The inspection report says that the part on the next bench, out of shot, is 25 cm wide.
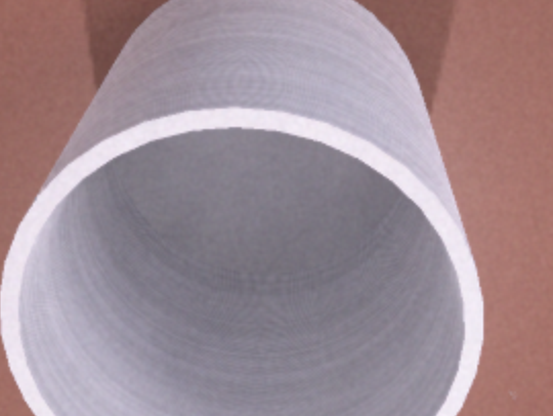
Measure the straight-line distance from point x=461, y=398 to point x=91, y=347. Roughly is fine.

Roughly 7 cm

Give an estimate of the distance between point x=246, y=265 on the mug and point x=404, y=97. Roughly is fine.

Roughly 8 cm

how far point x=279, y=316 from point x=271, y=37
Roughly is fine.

Roughly 8 cm

